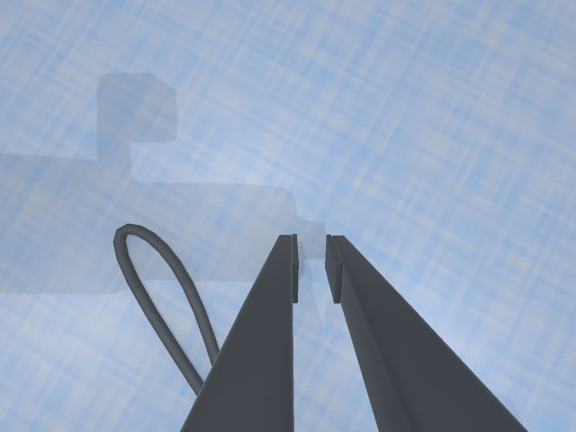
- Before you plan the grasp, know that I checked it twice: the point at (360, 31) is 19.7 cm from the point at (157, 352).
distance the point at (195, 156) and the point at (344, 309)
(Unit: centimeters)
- Roughly 10.6 cm.
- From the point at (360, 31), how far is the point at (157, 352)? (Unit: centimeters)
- 19.7 cm.
